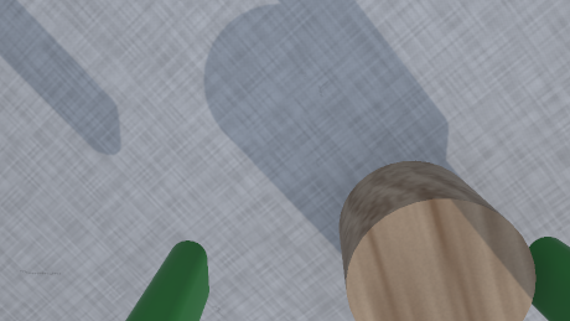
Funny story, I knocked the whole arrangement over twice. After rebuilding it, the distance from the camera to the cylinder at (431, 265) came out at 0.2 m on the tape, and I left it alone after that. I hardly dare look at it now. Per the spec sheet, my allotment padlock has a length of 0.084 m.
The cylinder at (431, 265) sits 0.2 m from the camera.
